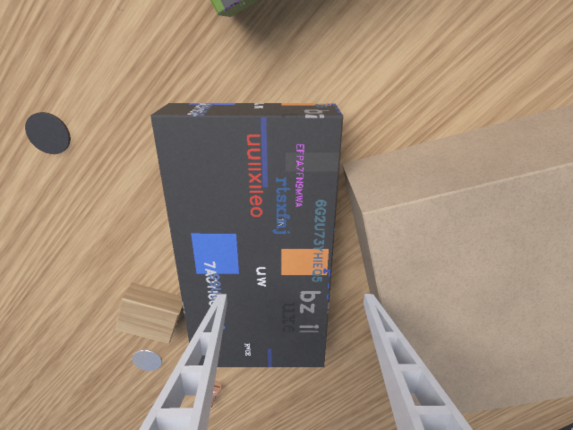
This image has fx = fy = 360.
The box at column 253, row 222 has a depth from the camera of 20.2 centimeters.
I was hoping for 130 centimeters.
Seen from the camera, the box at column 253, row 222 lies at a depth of 20.2 centimeters.
